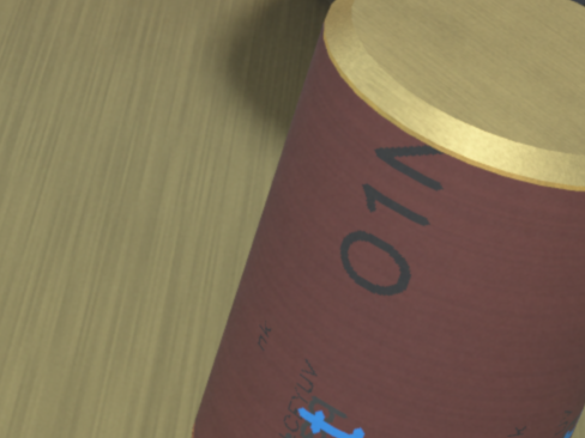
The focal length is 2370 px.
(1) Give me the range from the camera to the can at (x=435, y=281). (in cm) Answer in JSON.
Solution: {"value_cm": 42.9}
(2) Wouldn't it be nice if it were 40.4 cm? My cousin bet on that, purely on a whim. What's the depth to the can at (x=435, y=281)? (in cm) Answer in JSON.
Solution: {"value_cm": 42.9}
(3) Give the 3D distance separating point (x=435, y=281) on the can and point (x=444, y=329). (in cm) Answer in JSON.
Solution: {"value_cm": 1}
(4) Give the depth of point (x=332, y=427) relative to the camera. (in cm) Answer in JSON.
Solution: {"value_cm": 45.1}
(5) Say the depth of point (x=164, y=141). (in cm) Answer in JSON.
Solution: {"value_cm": 60}
